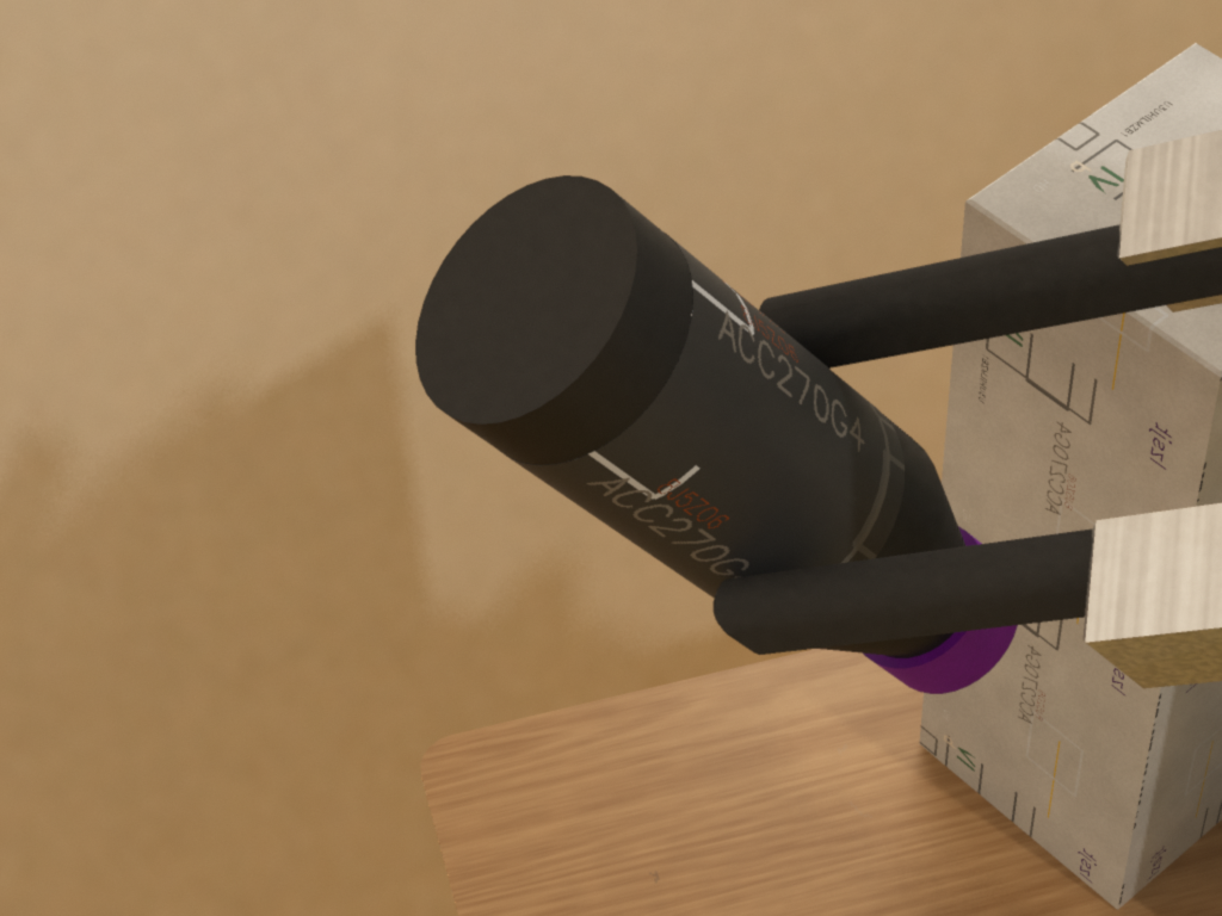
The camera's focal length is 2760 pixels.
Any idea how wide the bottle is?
0.043 m.
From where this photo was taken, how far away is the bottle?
0.429 m.
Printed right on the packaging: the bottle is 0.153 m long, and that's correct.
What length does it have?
0.153 m.
